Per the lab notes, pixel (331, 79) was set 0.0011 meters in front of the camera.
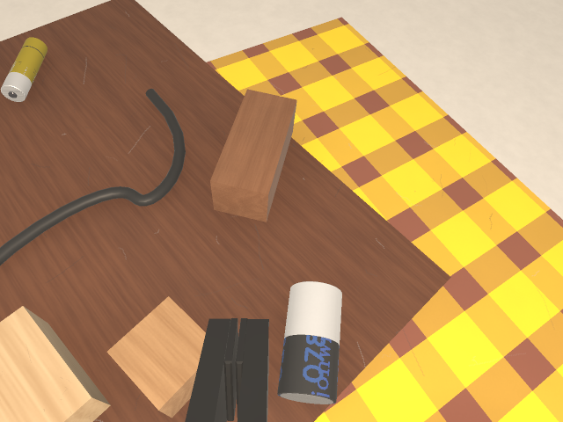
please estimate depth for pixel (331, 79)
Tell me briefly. About 0.309 meters, going by the photo. Is 0.0011 meters a typo?
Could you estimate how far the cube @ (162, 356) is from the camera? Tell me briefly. Close to 0.165 meters.
